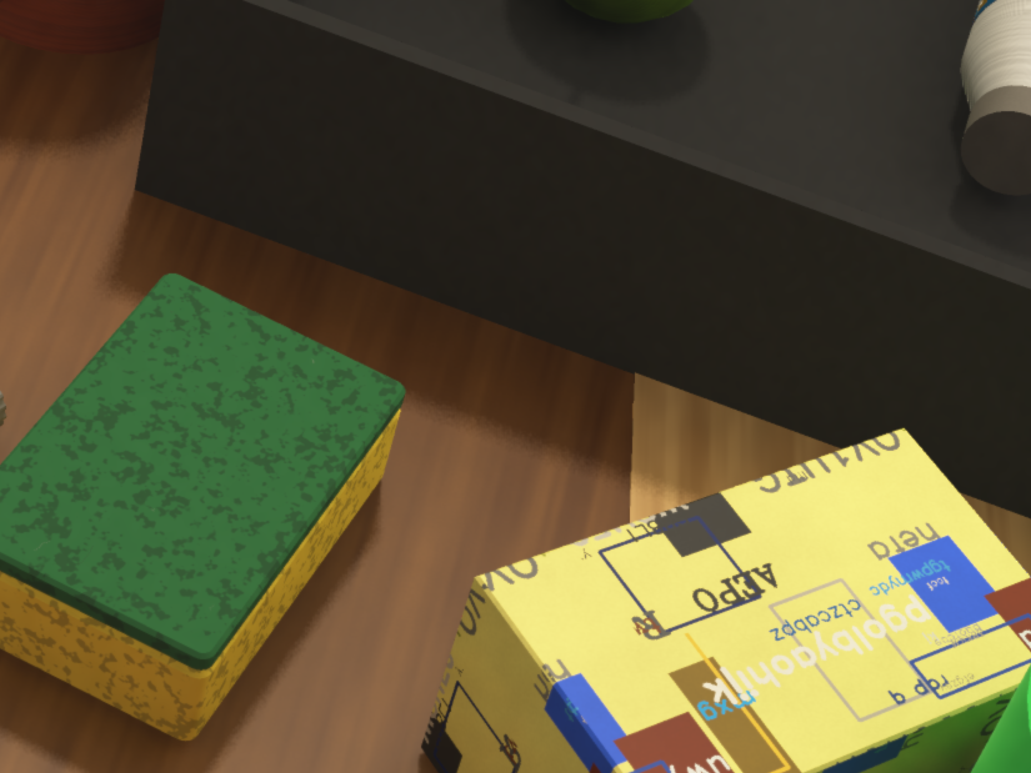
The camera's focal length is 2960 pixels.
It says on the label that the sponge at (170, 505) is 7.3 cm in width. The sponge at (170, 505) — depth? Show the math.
Physical size = 7.3 cm, as given
Edge pixels: (47, 411), (299, 591)
Size in pixels = √((299 − 47)² + (591 − 411)²) = 310 px
Depth = focal length × physical size ÷ size in pixels = 2960 × 7.3 ÷ 310 = 69.7 cm
